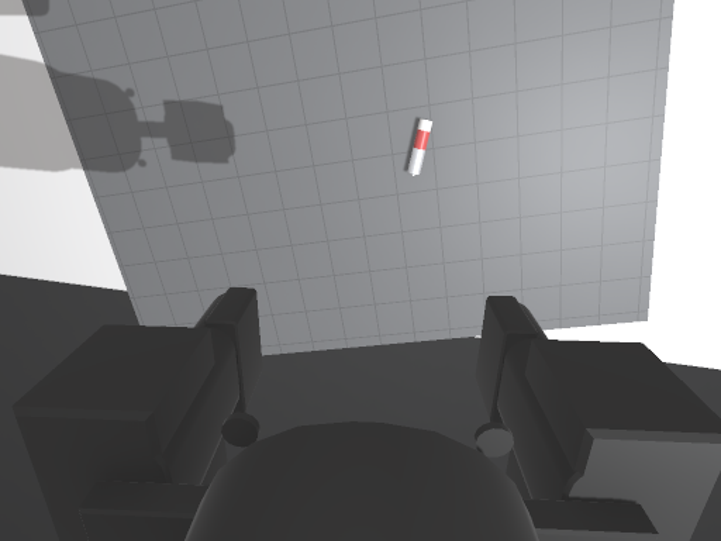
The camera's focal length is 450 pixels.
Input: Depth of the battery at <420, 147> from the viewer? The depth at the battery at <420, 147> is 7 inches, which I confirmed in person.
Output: 7 inches
